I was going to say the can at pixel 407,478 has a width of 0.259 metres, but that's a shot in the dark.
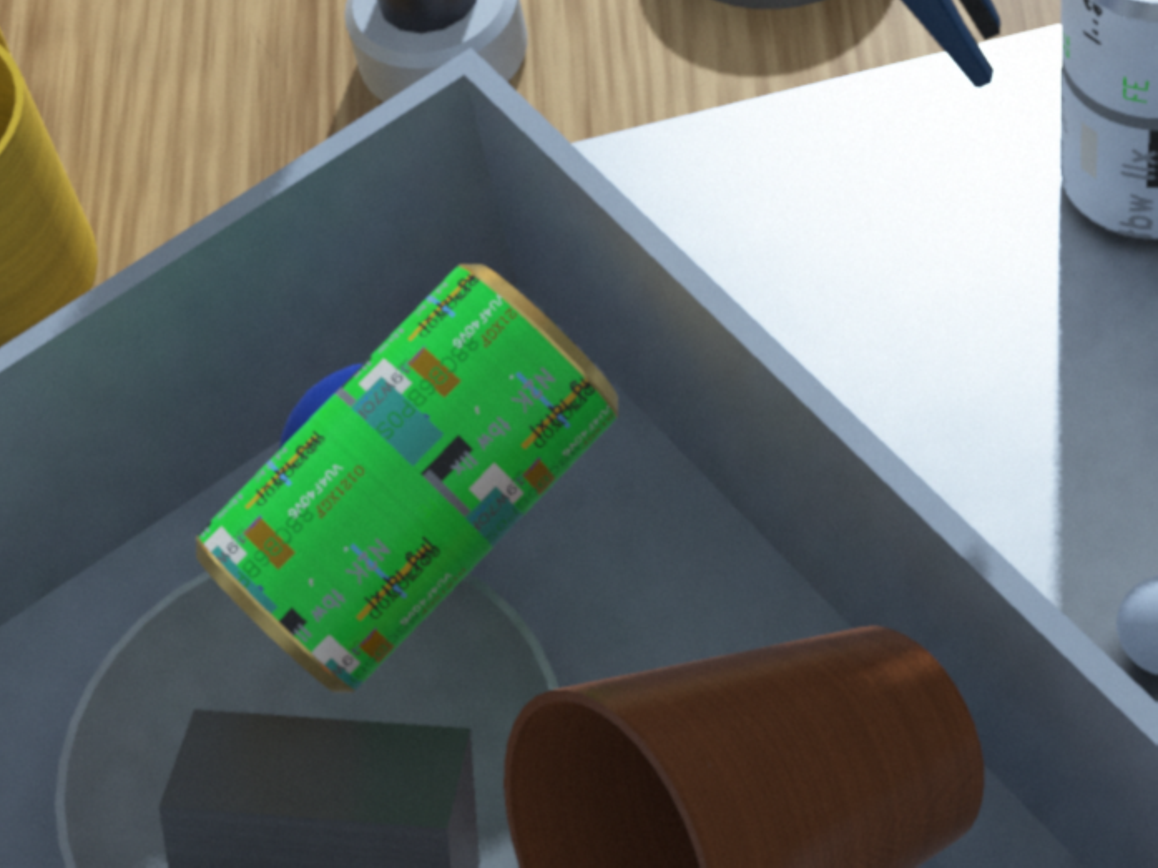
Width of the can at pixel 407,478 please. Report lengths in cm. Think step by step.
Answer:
Depth ~ 76.5 cm
Endpoints: (329, 400), (487, 553)
Size in pixels = sqrt((487 - 329)**2 + (553 - 400)**2) = 220 px
Focal length ~ 2600 px
Physical size = depth * size in pixels / focal length = 76.5 * 220 / 2600 = 6.5 cm
